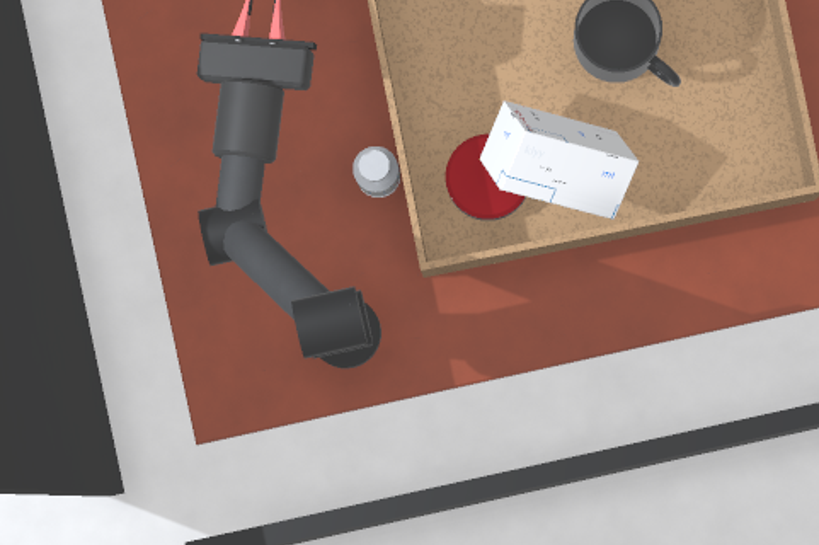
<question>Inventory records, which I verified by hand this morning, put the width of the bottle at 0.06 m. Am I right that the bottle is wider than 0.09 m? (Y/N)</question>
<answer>N</answer>
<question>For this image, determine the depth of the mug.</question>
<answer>5.57 m</answer>
